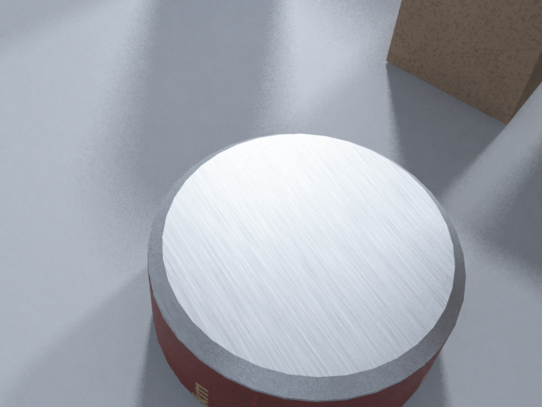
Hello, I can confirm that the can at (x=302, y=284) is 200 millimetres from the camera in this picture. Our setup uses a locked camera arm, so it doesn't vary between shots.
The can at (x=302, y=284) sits 200 millimetres from the camera.
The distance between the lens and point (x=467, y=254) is 257 millimetres.
